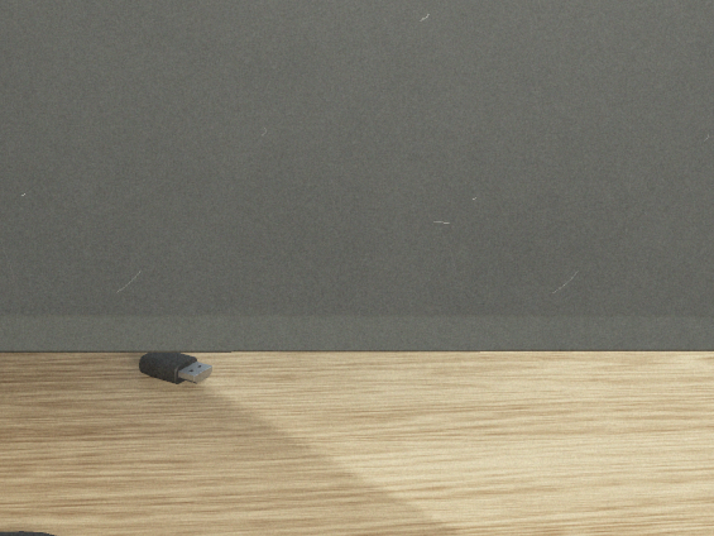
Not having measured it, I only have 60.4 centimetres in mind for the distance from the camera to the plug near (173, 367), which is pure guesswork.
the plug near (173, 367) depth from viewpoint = 68.6 centimetres
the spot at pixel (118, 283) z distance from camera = 42.2 centimetres
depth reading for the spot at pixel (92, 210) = 41.4 centimetres
